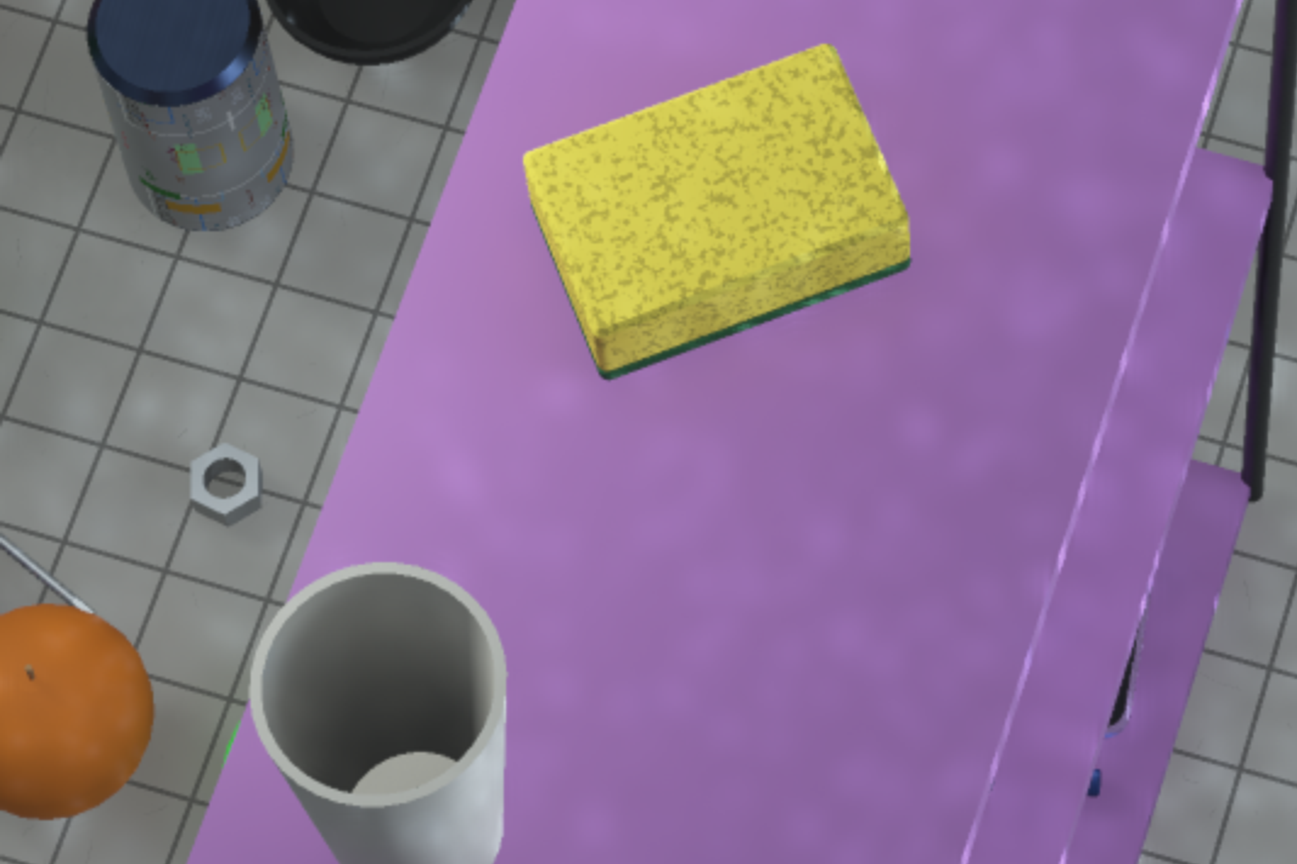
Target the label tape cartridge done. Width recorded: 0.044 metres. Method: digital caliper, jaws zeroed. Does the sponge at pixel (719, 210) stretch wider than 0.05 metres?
Yes.

